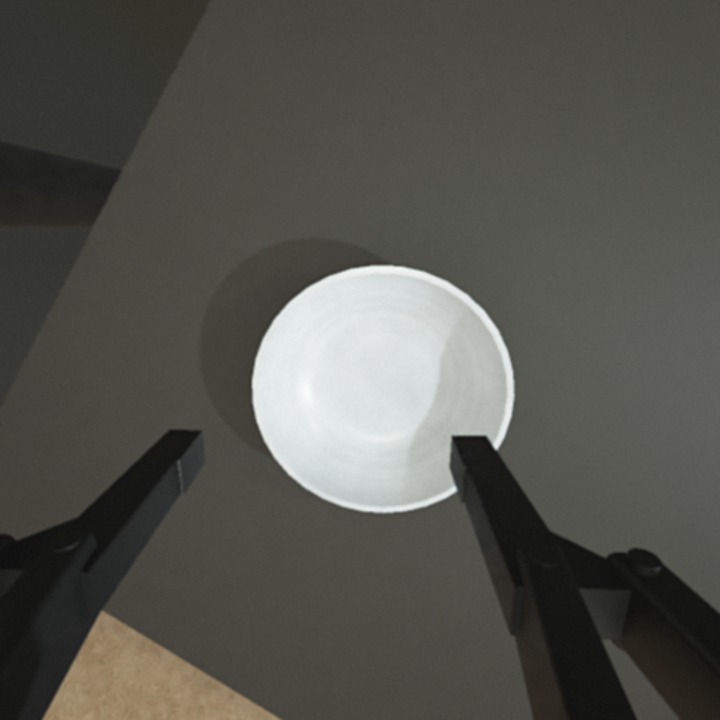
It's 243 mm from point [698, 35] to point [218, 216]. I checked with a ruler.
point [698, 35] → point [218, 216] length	243 mm
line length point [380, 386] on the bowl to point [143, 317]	142 mm
